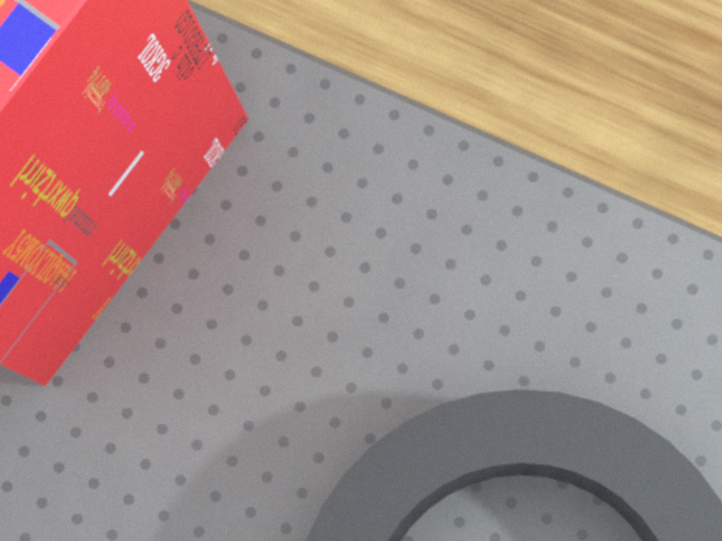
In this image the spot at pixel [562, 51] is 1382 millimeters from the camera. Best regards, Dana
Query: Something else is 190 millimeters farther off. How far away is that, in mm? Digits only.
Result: 1572
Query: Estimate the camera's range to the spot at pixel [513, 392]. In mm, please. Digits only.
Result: 533
